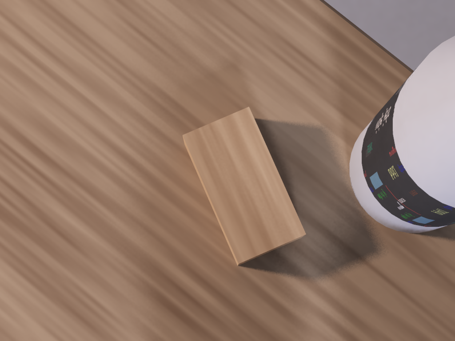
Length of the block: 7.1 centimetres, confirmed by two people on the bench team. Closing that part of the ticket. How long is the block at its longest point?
7.1 centimetres

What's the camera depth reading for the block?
about 47.9 centimetres

